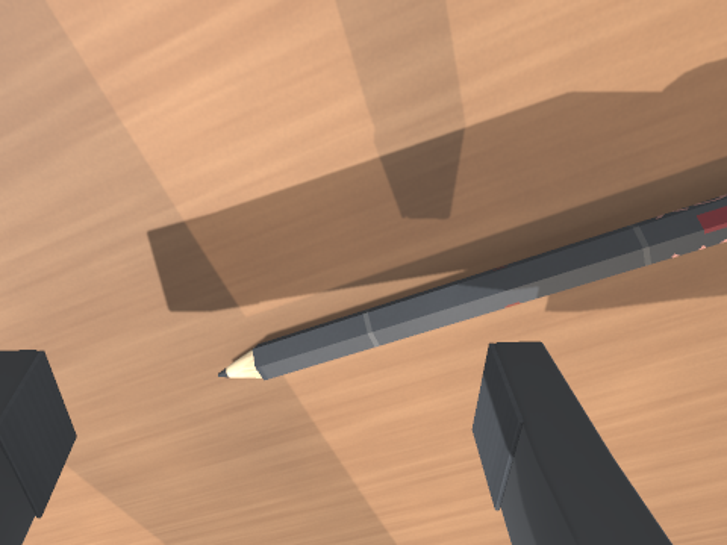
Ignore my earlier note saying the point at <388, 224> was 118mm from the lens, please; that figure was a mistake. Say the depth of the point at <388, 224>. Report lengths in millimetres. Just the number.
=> 122
